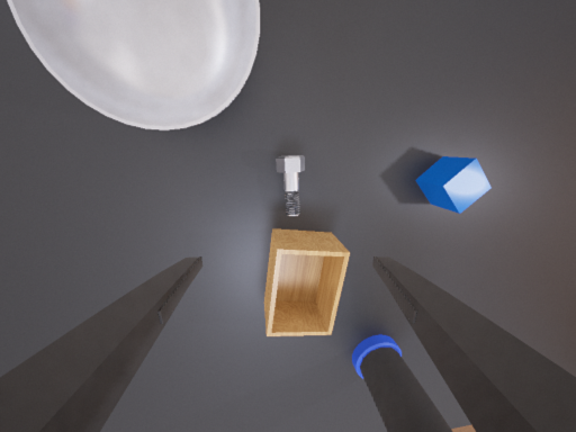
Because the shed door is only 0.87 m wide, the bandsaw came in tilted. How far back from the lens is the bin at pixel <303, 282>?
0.34 m.

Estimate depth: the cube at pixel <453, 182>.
0.28 m.

